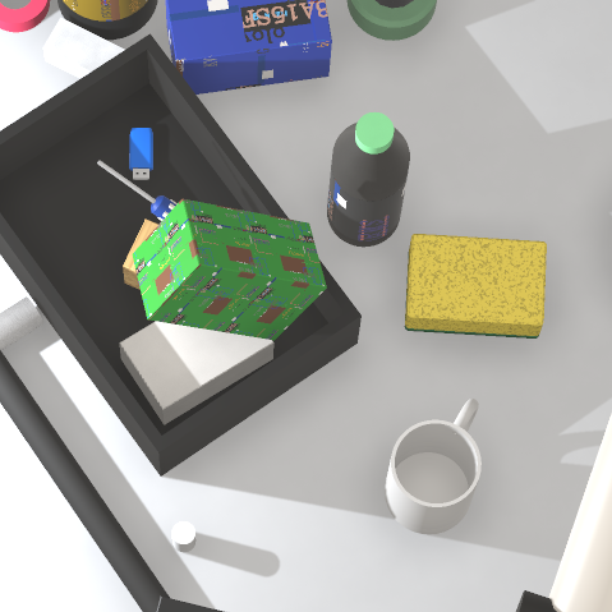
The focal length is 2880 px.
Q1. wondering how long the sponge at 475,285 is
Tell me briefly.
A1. About 0.11 m.

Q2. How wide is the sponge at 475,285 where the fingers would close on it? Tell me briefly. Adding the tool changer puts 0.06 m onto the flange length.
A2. I'd estimate 0.08 m.

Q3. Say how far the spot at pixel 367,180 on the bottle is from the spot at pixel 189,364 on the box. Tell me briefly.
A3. 0.21 m

